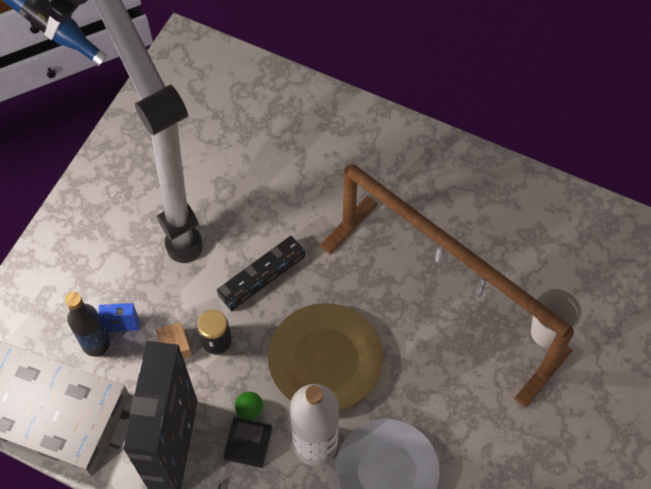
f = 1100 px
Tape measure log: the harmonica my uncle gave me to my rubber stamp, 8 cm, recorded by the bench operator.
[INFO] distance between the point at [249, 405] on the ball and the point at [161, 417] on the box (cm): 31
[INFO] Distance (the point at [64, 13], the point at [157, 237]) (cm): 52
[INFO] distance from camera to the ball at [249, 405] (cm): 216
